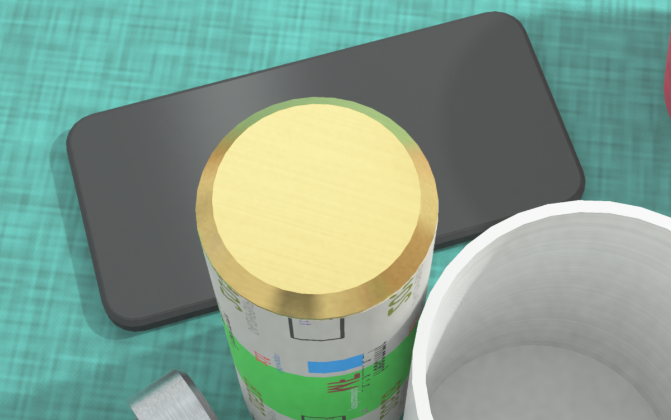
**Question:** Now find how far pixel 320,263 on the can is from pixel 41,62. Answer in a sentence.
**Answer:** From pixel 320,263 on the can to pixel 41,62 it is 21 cm.

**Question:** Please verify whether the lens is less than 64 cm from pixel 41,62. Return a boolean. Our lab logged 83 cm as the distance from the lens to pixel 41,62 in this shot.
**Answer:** false

